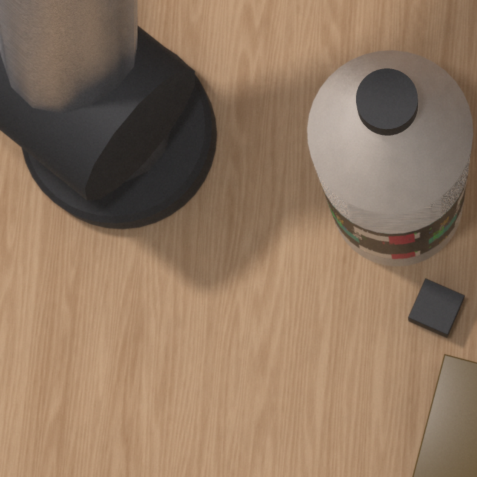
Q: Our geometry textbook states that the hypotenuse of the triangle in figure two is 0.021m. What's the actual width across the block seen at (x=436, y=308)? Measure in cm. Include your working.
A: Depth ≈ 107.6 cm
Endpoints: (415, 299), (455, 316)
Apparent size = √((455 - 415)² + (316 - 299)²) = 43 px
Focal length ≈ 1670 px
Actual size = depth · apparent size / focal length = 107.6 · 43 / 1670 = 2.8 cm
